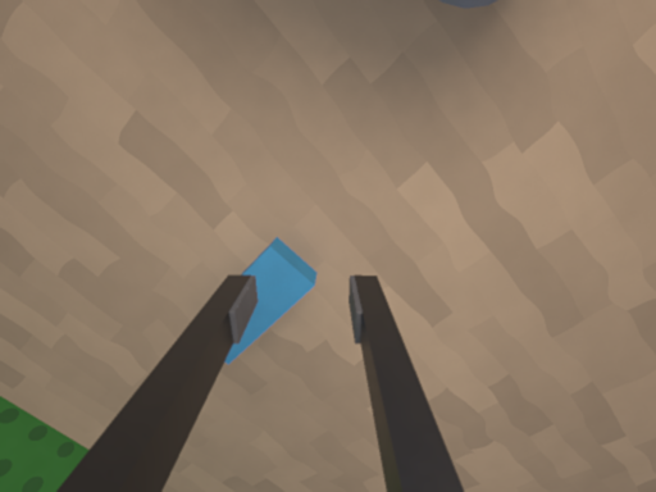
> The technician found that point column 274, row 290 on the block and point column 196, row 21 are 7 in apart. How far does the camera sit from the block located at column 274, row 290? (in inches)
7.6 in.
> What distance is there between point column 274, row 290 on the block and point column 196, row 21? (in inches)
7 in.
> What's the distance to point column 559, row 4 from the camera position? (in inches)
5.9 in.
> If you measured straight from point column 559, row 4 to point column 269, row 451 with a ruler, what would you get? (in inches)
17.2 in.
